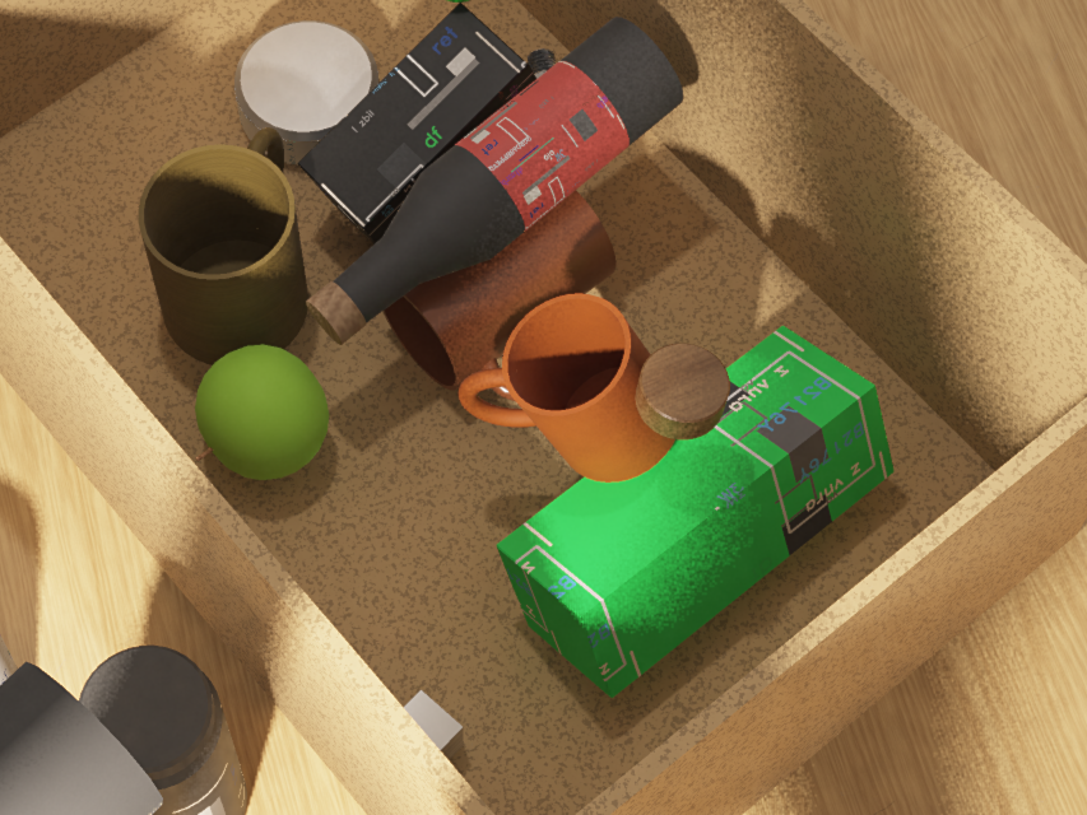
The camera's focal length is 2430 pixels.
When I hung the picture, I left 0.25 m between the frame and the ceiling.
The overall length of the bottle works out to 0.23 m.
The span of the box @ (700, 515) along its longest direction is 0.22 m.
